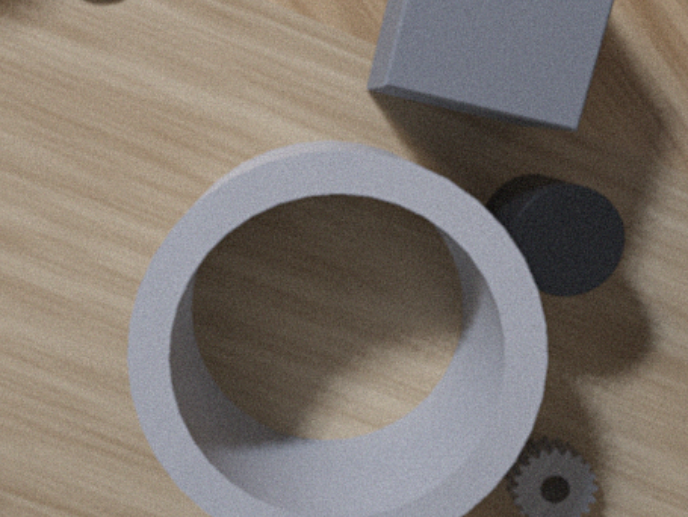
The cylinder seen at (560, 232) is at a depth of 8.5 in.
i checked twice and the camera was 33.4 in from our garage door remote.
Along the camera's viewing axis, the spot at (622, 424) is 10.2 in out.
